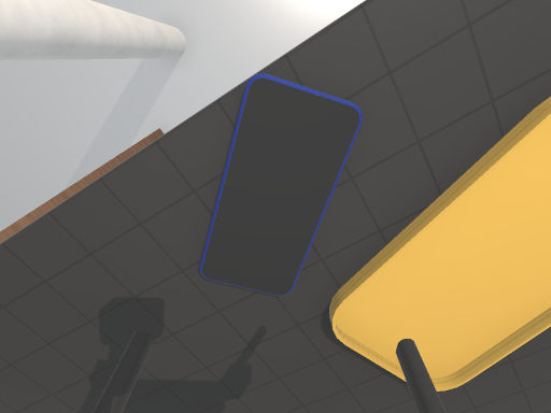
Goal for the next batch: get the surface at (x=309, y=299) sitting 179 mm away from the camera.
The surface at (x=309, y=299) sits 253 mm from the camera.
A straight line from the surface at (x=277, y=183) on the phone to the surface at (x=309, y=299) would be 105 mm long.
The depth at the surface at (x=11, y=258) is 232 mm.
